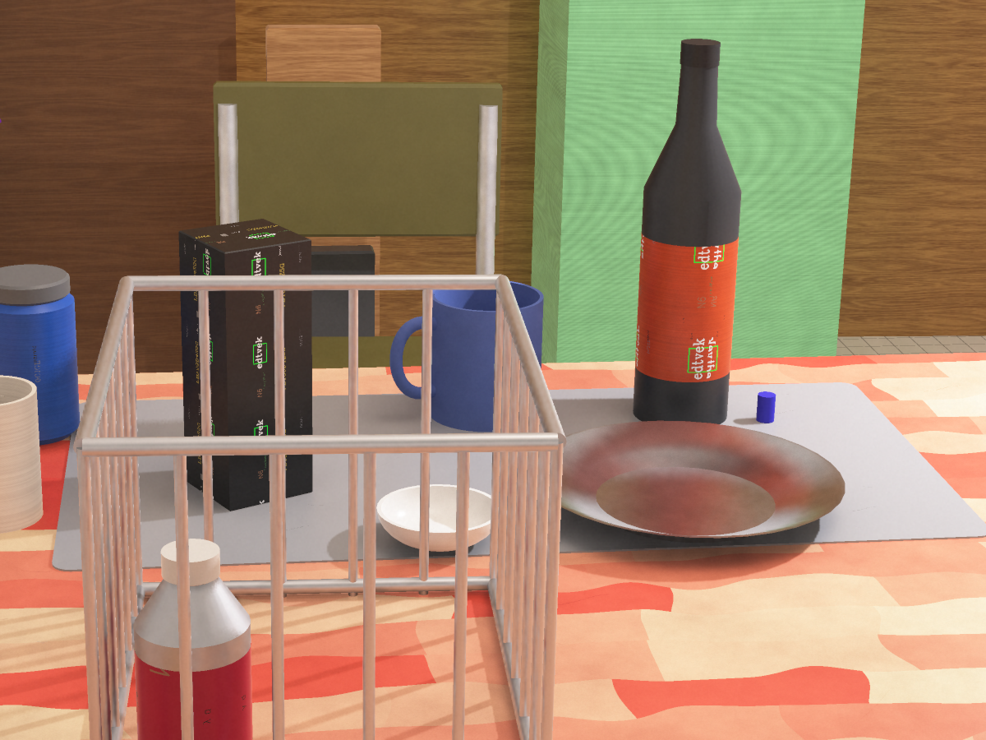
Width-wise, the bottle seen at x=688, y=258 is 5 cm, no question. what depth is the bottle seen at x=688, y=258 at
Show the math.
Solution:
Actual size = 5.0 cm (from the question)
Opposite edges: (642, 228), (738, 233)
Apparent size = √((738 - 642)² + (233 - 228)²) = 96 px
Focal length ≈ 2030 px
Depth = focal length × actual size / apparent size = 2030 × 5.0 / 96 = 105.7 cm
